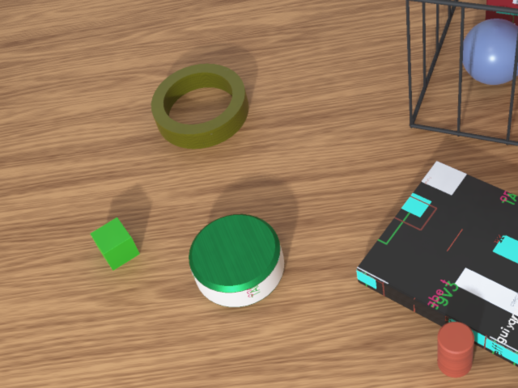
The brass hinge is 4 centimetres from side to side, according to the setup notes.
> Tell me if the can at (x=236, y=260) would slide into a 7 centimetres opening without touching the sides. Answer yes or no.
no
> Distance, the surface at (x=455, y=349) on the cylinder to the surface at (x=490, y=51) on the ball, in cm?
32 centimetres
